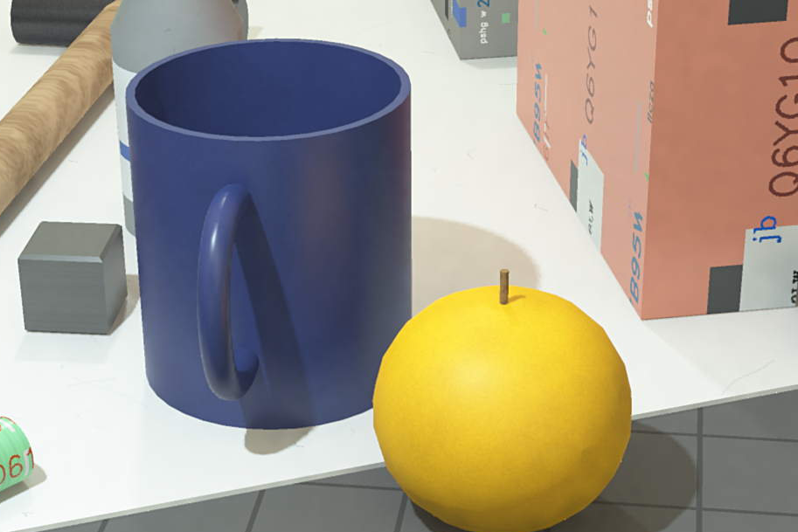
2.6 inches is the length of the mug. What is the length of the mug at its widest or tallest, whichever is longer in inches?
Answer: 2.6
